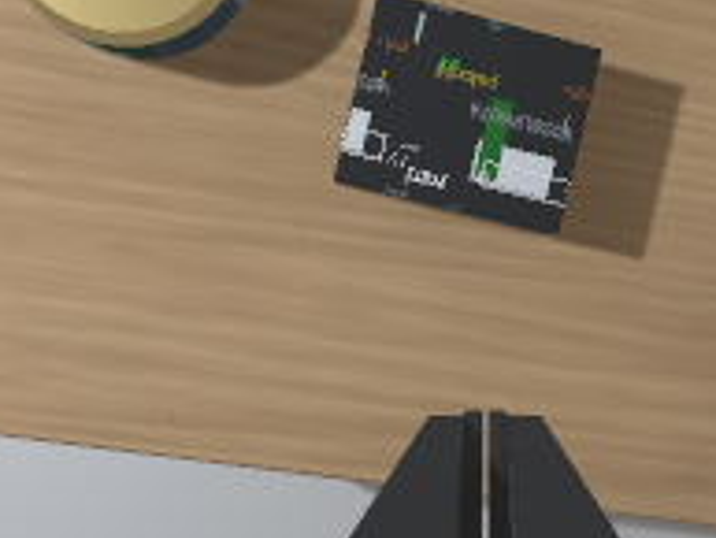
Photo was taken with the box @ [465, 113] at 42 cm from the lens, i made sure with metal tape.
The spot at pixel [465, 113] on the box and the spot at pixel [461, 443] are 30.7 cm apart.
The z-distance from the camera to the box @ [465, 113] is 42 cm.
